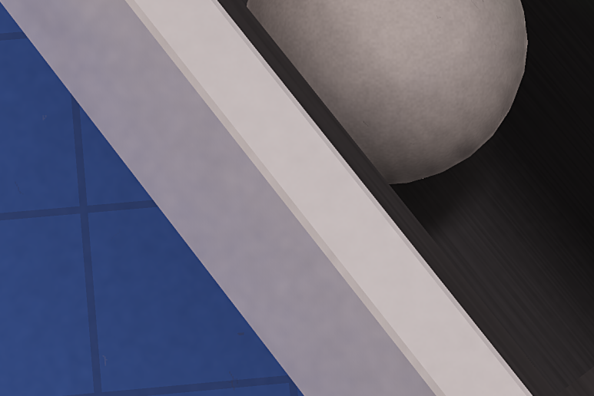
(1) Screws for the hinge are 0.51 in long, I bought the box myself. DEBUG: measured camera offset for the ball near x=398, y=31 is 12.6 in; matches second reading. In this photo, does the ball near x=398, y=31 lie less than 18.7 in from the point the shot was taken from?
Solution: Yes
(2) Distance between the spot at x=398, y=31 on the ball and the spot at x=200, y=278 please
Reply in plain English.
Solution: Taking depth into account, the spot at x=398, y=31 on the ball and the spot at x=200, y=278 are 5.9 in apart.
